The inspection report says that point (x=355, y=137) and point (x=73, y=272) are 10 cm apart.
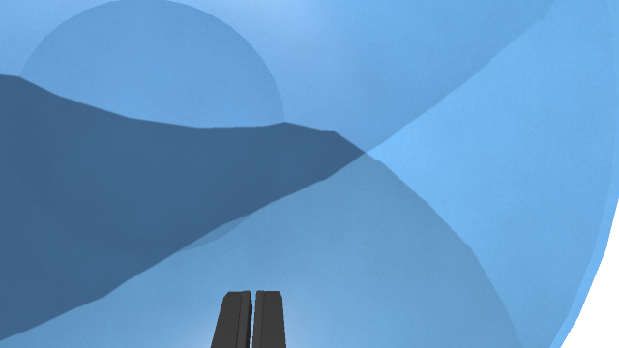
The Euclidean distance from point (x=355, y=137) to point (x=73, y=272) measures 10 cm.
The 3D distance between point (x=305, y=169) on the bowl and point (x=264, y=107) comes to 2.5 cm.
